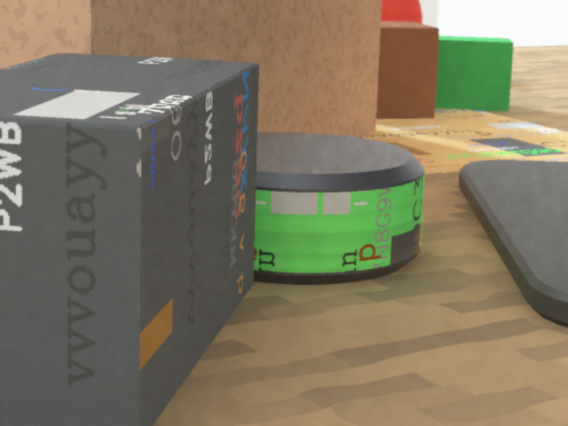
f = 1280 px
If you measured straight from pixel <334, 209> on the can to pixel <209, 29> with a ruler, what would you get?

About 127 mm.

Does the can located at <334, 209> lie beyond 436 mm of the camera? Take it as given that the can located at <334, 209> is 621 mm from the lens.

Yes.

